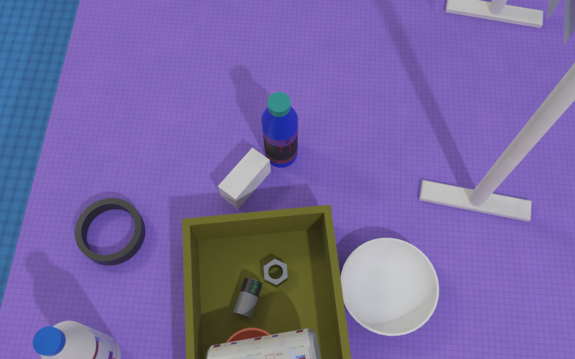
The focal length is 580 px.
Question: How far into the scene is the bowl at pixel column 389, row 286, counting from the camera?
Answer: 0.806 m

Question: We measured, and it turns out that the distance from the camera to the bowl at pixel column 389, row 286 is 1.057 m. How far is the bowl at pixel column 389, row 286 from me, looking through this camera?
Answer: 1.057 m

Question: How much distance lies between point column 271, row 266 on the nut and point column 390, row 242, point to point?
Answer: 0.221 m

